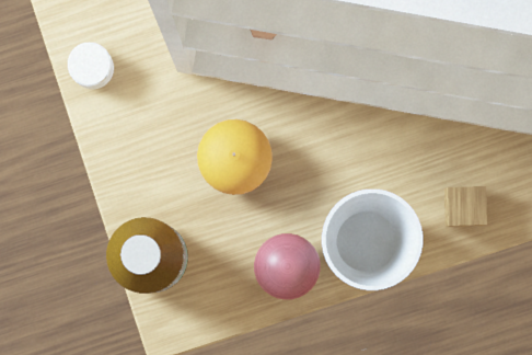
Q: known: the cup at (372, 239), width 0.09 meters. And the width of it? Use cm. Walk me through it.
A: Real size = 9.0 cm (as stated)
No estimate is needed, so the answer is 9.0 cm.
